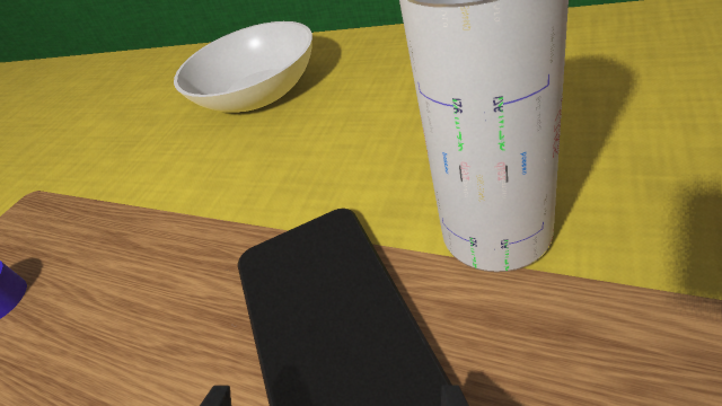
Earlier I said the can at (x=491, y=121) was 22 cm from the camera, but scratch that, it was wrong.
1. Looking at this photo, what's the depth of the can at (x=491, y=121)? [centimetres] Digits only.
15.6
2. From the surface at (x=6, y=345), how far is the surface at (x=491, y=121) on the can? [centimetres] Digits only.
28.8
